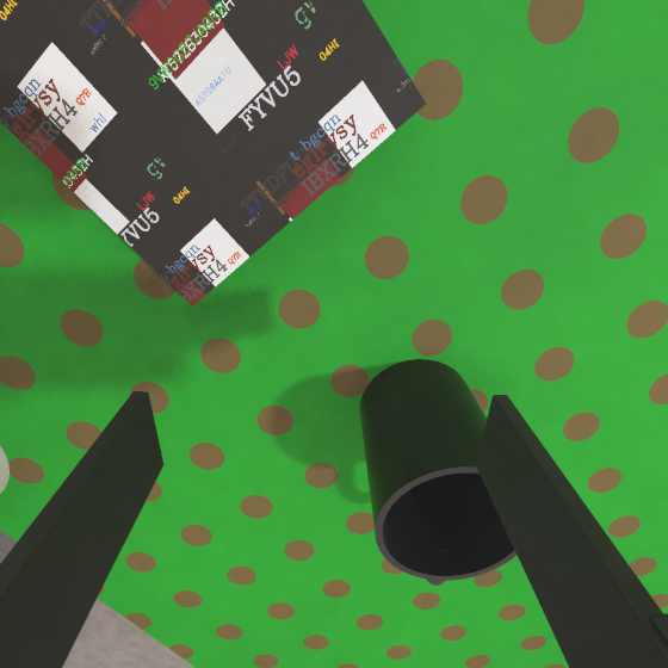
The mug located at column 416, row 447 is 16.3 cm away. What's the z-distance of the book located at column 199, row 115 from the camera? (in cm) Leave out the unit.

15.5

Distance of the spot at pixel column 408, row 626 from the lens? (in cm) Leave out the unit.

33.1

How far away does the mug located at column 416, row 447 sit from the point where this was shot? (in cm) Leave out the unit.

16.3

